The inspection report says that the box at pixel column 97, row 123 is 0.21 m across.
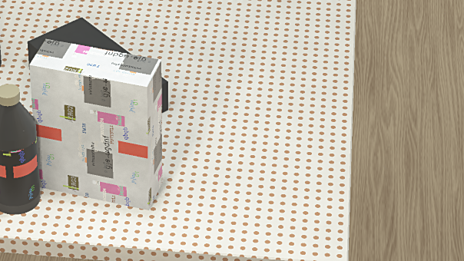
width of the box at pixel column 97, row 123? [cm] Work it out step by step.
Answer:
Actual size ≈ 21.0 cm (as stated)
So the width is 21.0 cm.
